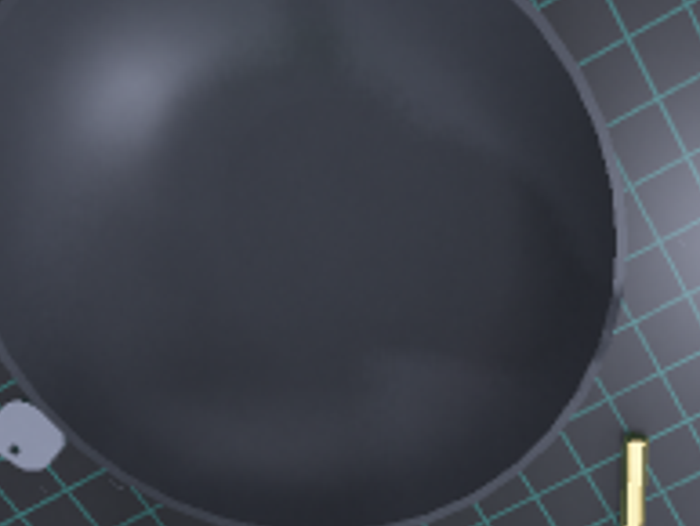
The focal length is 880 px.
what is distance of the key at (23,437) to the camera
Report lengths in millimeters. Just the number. 345
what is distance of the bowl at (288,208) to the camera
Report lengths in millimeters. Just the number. 301
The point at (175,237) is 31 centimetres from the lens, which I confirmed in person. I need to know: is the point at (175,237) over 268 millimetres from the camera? yes
